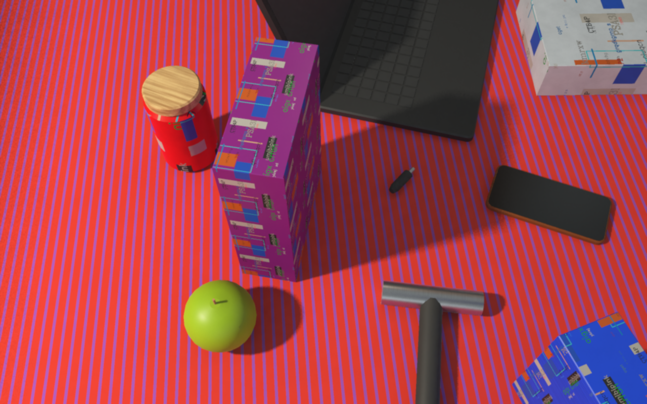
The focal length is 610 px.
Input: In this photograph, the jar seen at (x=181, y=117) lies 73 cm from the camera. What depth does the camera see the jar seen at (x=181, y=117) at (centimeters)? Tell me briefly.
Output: 73 cm.
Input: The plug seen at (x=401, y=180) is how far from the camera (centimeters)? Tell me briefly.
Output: 80.1 cm from the camera.
